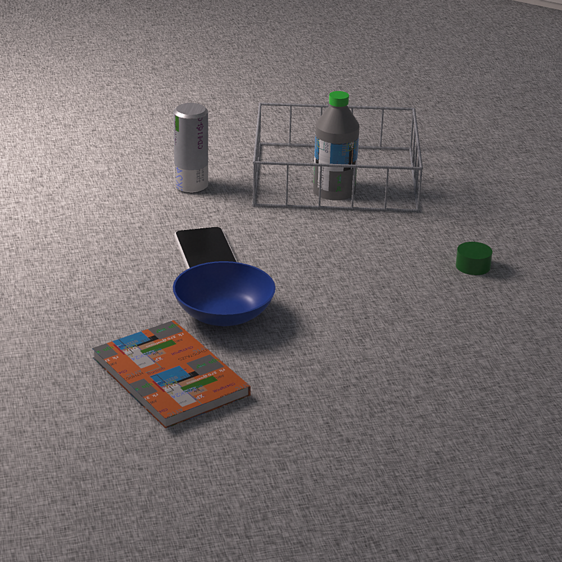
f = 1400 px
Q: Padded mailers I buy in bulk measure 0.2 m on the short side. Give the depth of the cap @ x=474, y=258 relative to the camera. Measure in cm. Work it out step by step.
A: Physical size ≈ 5.0 cm
Endpoints: (456, 256), (491, 260)
Apparent size = √((491 - 456)² + (260 - 256)²) = 35 px
Depth = focal length × physical size / apparent size = 1400 × 5.0 / 35 = 200.0 cm
